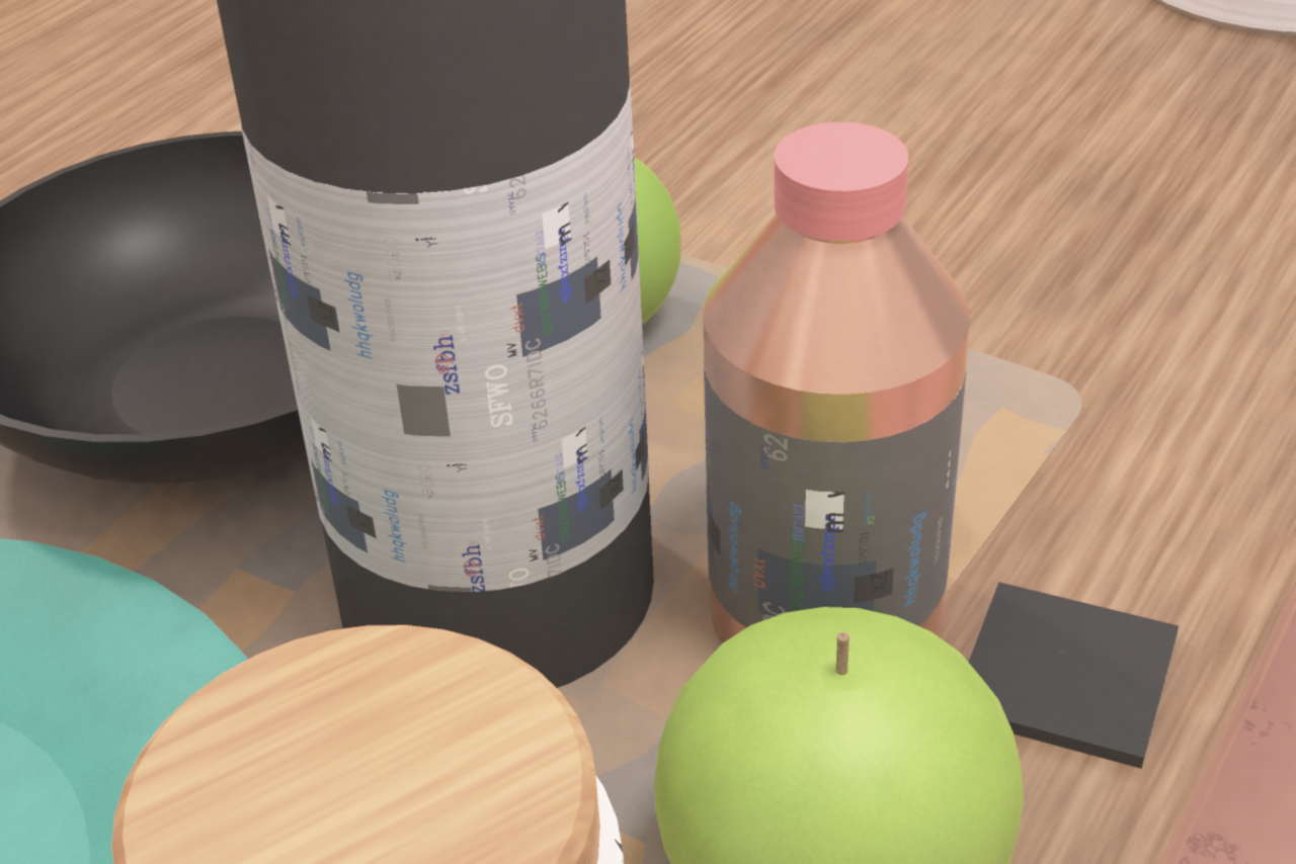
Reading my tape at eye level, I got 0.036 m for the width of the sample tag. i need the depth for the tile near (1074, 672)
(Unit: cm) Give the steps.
Physical size ~ 4.8 cm
Edge pixels: (974, 648), (1160, 697)
Apparent size = sqrt((1160 - 974)**2 + (697 - 648)**2) = 192 px
Focal length ~ 1840 px
Depth = focal length * physical size / apparent size = 1840 * 4.8 / 192 = 46.0 cm
